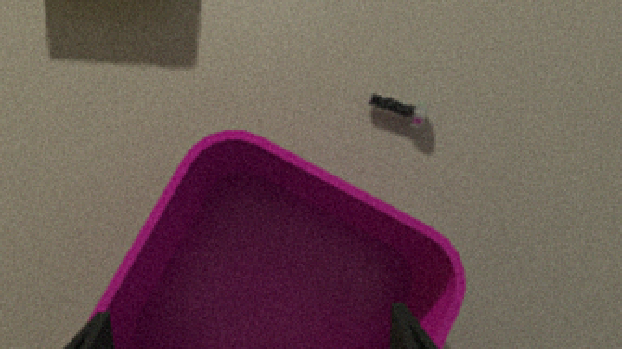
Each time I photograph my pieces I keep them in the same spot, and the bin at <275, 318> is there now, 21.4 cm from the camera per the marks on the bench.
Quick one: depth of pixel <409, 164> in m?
0.23 metres
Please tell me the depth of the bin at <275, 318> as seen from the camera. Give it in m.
0.214 metres
